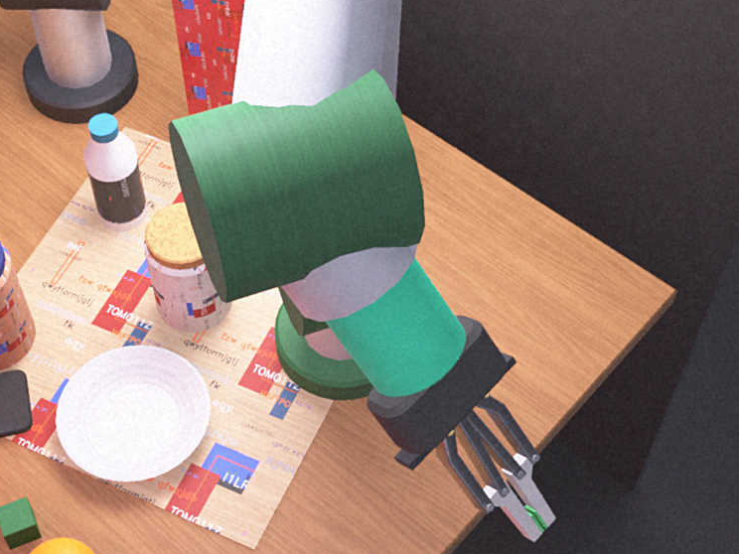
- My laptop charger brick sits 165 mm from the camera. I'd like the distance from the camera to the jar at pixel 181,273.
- approx. 1295 mm
